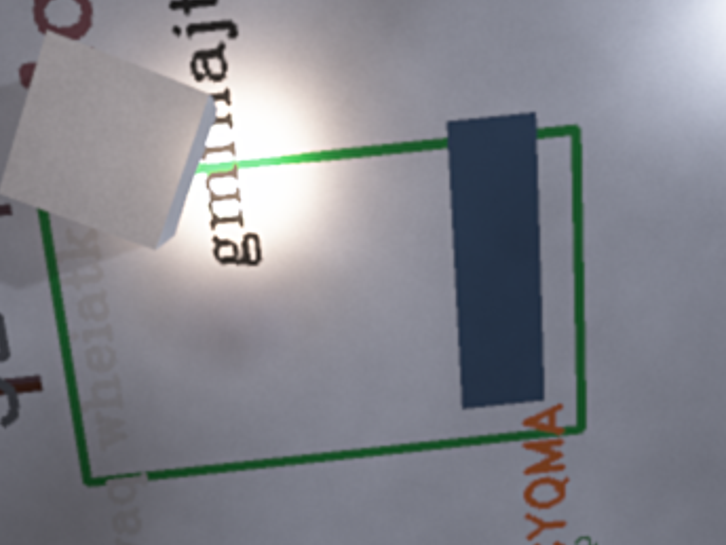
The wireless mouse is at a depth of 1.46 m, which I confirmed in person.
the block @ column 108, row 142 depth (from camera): 0.14 m
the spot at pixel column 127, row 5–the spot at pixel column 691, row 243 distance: 0.16 m
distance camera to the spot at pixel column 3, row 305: 0.17 m
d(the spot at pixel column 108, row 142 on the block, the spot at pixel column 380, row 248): 0.08 m
